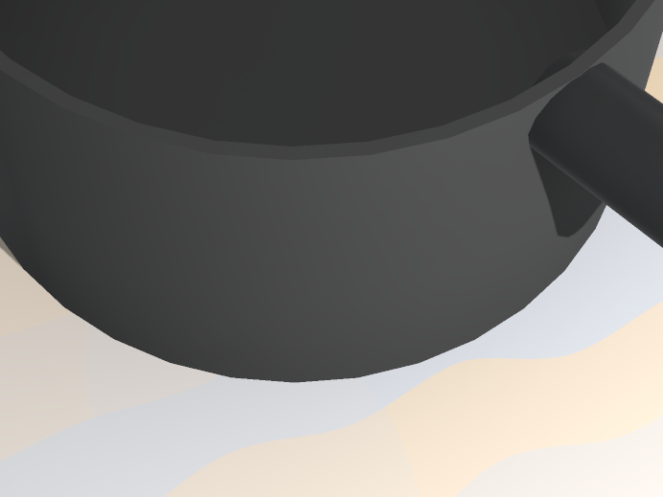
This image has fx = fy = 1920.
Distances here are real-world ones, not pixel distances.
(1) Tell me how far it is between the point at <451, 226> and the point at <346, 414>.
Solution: 6.5 centimetres
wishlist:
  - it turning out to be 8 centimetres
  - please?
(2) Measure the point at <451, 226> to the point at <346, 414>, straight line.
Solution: 6.5 centimetres
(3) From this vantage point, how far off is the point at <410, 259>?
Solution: 39.3 centimetres
